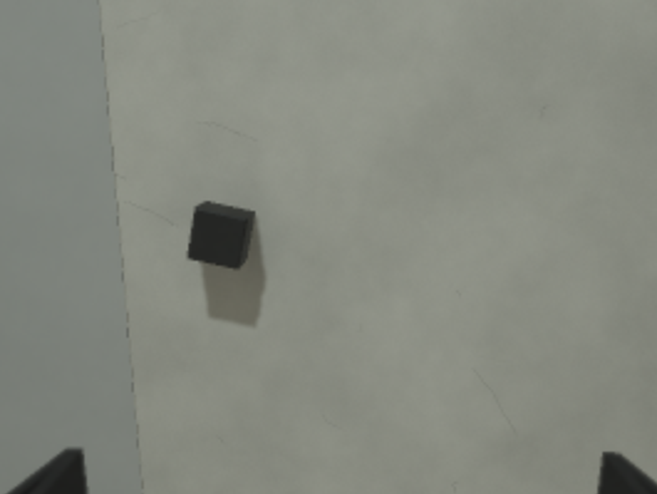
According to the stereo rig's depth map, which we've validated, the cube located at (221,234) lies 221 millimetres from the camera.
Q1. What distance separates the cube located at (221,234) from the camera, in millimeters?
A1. The depth is 221 millimetres.

